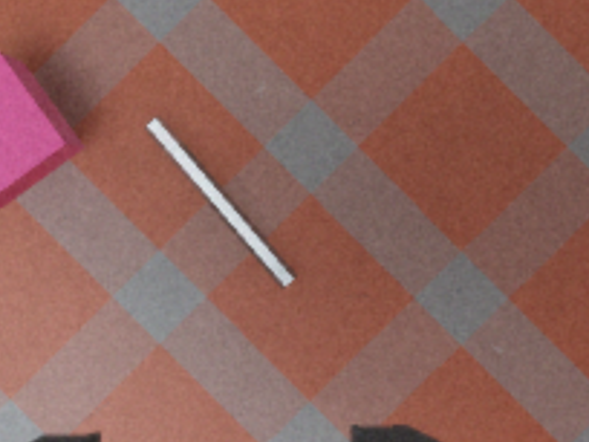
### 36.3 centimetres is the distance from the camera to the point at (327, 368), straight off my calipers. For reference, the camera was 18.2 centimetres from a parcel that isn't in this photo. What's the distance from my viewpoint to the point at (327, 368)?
36.3 centimetres

